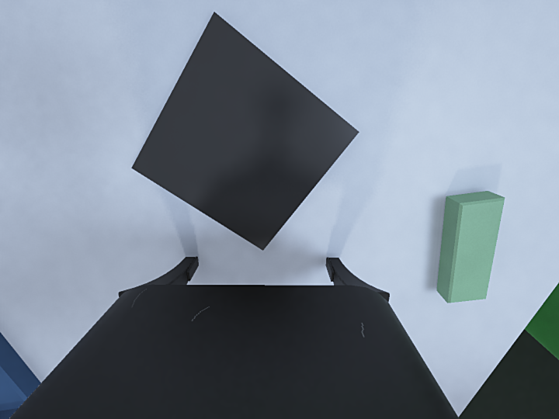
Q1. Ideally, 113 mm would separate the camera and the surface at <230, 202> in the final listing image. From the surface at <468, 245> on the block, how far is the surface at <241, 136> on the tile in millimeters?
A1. 143 mm

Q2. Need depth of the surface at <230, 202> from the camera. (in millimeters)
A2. 153 mm

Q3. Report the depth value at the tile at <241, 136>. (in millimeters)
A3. 139 mm

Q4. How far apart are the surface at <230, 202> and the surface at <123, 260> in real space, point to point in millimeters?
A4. 84 mm

